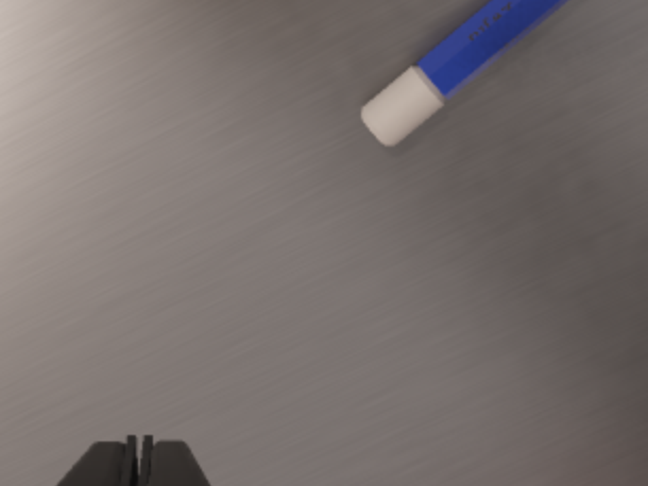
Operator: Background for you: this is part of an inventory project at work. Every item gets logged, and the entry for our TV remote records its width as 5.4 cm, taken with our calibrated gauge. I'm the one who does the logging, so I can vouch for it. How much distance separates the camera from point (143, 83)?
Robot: 20.4 cm
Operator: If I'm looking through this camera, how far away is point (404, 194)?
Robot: 21.4 cm
